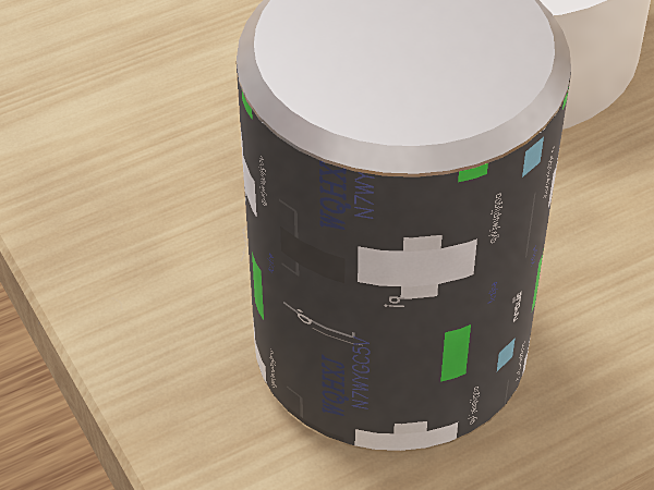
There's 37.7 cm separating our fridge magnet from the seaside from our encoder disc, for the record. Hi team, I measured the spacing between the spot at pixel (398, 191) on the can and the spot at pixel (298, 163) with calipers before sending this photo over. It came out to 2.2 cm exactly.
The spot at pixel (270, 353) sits 37.5 cm from the camera.
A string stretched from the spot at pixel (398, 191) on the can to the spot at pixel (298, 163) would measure 2.2 cm.
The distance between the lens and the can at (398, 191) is 30.7 cm.
